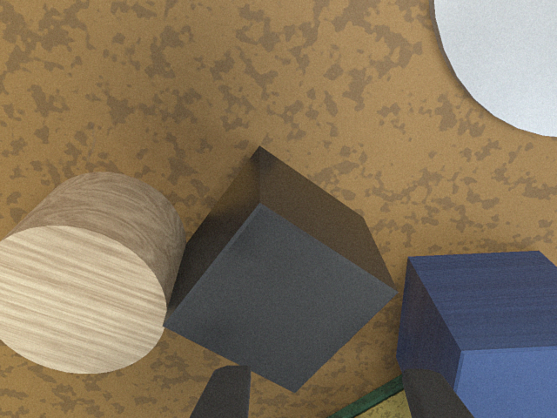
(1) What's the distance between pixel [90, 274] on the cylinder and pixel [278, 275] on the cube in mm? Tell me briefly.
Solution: About 47 mm, straight-line.
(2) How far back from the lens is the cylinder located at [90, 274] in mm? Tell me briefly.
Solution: Close to 109 mm.
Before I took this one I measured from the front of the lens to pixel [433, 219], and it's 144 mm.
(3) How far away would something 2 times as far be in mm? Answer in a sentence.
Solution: That would be 288 mm.
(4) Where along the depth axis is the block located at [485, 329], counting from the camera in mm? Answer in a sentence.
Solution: That's 116 mm.
